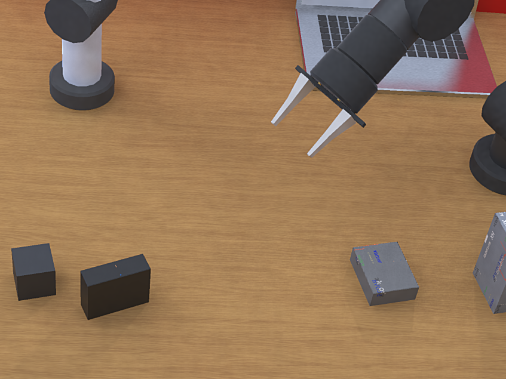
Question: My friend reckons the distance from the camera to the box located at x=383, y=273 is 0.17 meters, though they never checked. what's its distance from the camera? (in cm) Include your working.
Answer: Physical size ≈ 7.5 cm
Edge pixels: (360, 283), (407, 263)
Apparent size = √((407 - 360)² + (283 - 263)²) = 51 px
Focal length ≈ 1070 px
Depth = focal length × physical size / apparent size = 1070 × 7.5 / 51 = 157.4 cm
